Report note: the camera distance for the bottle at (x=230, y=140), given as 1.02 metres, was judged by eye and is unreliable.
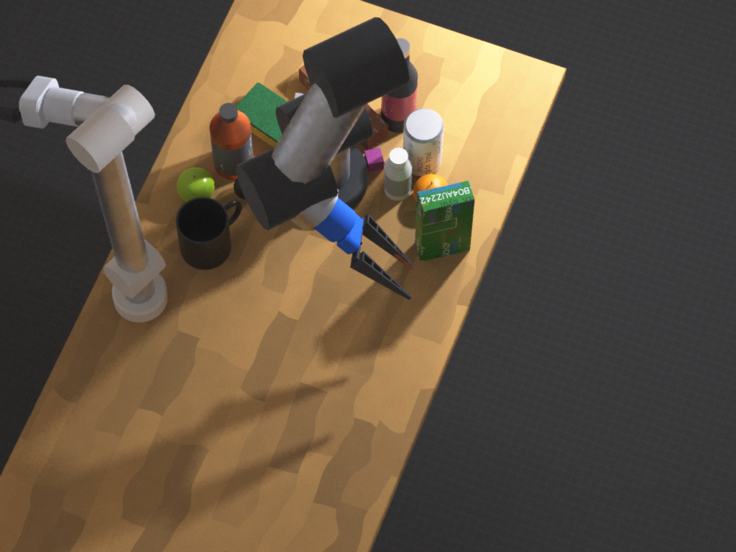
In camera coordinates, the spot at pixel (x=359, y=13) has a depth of 4.05 metres.
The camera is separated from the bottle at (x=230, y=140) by 3.8 metres.
